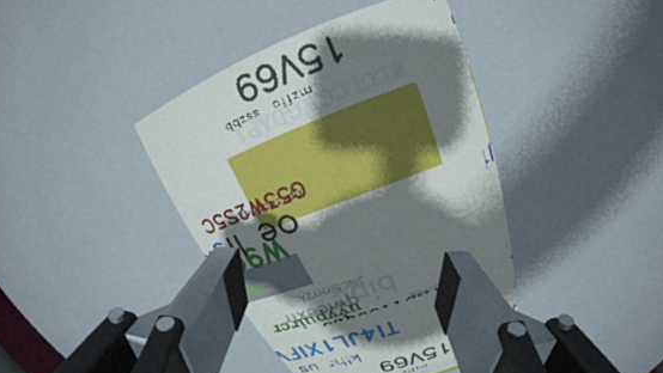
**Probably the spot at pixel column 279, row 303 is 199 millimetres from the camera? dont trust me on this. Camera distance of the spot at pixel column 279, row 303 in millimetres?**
About 158 millimetres.

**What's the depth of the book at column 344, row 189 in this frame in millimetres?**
About 135 millimetres.

